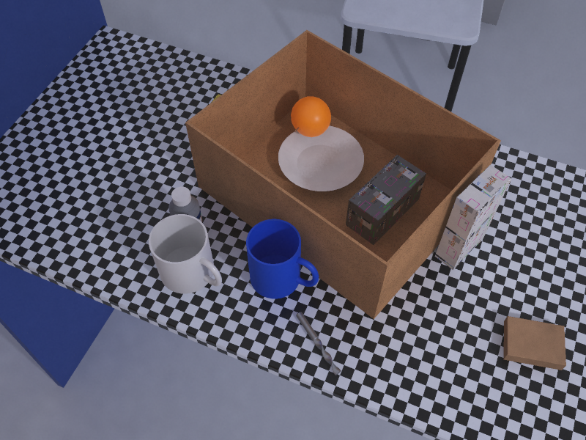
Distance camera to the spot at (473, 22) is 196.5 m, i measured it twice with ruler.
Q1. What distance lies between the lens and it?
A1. I think there's been a mix-up: it looks like 196.5 cm, not 196.5 m.

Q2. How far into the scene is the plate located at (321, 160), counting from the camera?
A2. The camera is 116.4 cm from the plate located at (321, 160).

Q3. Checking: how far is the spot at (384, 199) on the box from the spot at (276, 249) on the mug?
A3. I get 19.8 cm.

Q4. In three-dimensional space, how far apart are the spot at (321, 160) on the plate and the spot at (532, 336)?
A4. Straight line: 47.6 cm.

